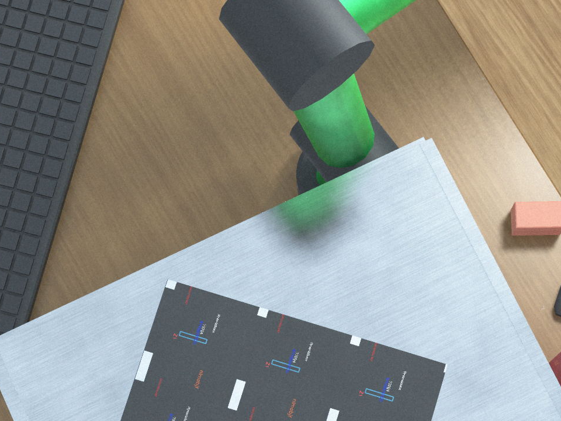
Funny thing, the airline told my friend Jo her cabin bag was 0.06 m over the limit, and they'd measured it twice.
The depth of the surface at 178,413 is 1.16 m.
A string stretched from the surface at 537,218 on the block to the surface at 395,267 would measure 0.29 m.
